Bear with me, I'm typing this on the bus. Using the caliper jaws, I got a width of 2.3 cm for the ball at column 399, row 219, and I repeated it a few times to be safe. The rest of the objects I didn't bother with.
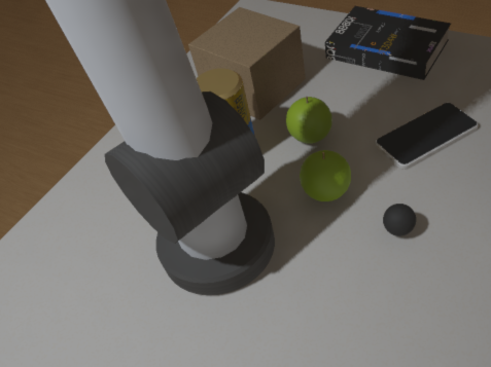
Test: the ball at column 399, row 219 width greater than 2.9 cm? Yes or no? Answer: no
